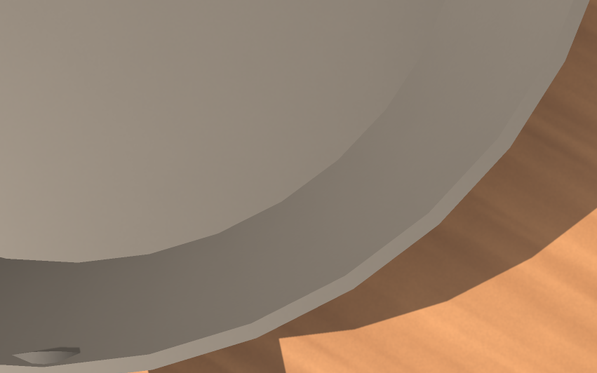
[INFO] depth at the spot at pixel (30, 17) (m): 0.295
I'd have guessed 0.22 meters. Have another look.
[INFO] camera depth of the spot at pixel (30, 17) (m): 0.295
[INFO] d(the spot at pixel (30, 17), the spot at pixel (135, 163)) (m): 0.043
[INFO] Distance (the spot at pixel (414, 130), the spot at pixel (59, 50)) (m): 0.085
